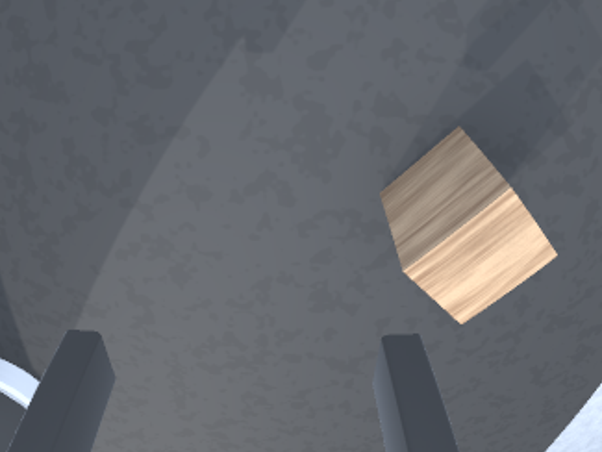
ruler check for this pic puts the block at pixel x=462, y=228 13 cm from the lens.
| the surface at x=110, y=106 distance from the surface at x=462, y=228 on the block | 14 cm. |
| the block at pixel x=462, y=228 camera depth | 13 cm. |
